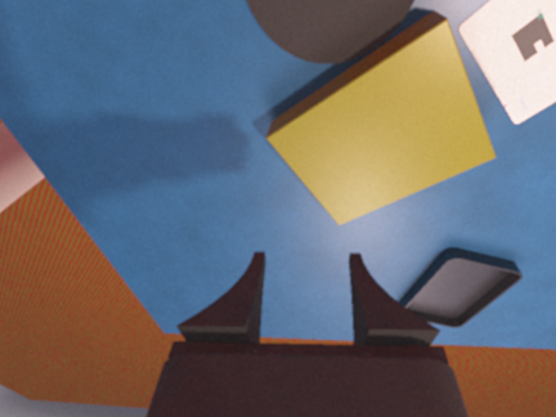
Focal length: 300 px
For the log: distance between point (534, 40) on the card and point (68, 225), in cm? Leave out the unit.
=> 219.9
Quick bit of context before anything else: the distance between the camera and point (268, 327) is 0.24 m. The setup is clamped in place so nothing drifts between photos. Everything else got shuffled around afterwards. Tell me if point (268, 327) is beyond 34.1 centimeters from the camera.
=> no
